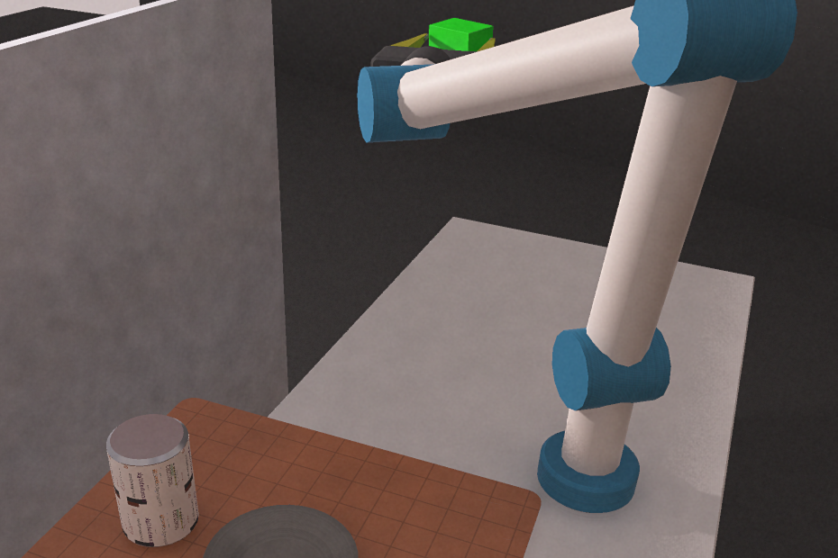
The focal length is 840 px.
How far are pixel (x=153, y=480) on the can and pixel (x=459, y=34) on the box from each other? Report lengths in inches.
I get 27.8 inches.

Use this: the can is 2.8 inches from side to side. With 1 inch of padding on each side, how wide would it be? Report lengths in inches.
That comes to 4.8 inches.

